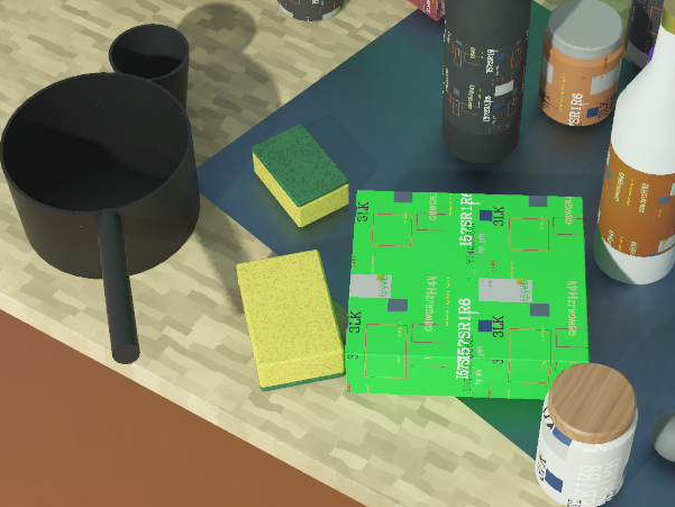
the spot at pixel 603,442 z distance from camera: 1.157 m
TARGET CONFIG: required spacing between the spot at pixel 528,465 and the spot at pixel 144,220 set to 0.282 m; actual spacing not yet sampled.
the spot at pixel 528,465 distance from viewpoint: 1.265 m
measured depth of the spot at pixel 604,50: 1.42 m
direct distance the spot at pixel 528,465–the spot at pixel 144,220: 0.396 m
